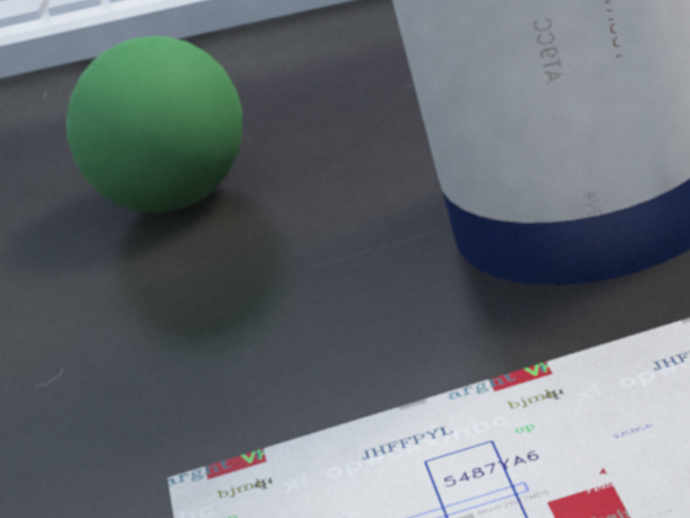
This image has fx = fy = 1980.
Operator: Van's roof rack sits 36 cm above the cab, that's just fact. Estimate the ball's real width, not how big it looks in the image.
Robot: 4.2 cm
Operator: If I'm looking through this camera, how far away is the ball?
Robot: 45.9 cm
